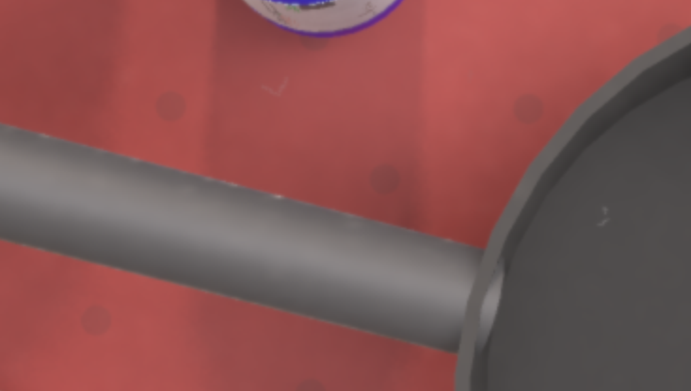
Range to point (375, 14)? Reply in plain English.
0.577 m, roughly.
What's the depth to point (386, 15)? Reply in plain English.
Estimated at 0.593 m.
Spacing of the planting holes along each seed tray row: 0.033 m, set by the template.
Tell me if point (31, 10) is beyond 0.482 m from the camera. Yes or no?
yes
